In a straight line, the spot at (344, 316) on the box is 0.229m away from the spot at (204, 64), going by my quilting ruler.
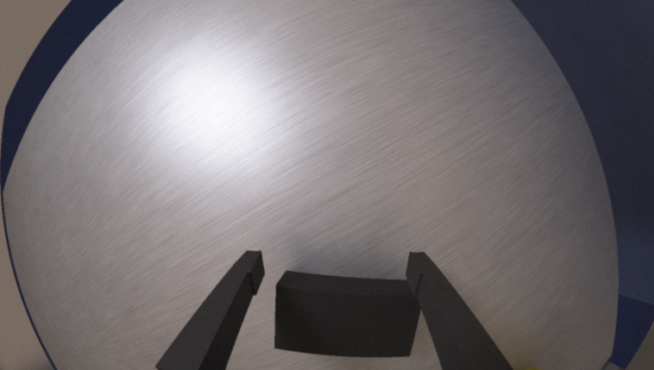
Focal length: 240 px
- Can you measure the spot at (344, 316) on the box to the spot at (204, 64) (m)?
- From what you told me, 0.229m.
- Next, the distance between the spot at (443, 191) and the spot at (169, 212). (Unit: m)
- I get 0.221m.
